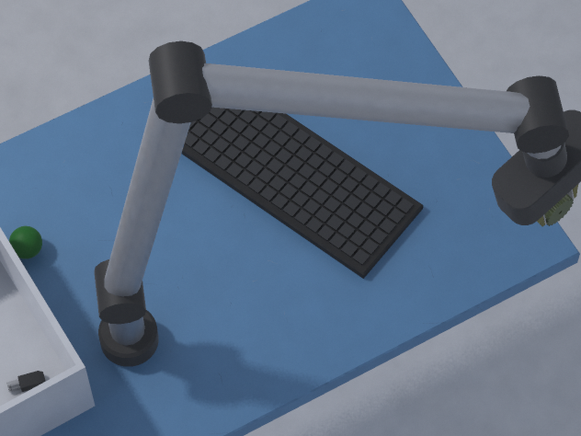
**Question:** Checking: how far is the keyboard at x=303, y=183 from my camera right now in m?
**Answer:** 2.47

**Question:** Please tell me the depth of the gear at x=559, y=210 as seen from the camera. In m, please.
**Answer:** 2.22

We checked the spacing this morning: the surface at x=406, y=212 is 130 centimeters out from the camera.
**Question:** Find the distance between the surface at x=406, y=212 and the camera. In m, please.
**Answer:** 1.3

